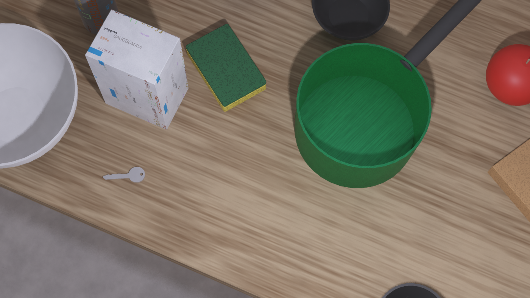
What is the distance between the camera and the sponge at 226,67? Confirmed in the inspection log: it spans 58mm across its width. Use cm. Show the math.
Physical size ≈ 5.8 cm (your figure)
Edge pixels: (204, 81), (247, 53)
Apparent size = √((247 - 204)² + (81 - 53)²) = 51 px
Focal length ≈ 840 px
Depth = focal length × physical size / apparent size = 840 × 5.8 / 51 = 95.5 cm
